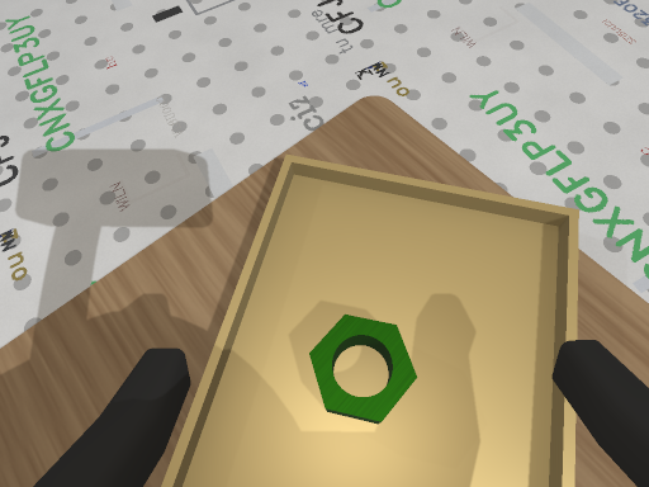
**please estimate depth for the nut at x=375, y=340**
11.7 cm

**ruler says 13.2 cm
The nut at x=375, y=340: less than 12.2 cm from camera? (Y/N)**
N

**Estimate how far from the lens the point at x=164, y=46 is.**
22.3 cm

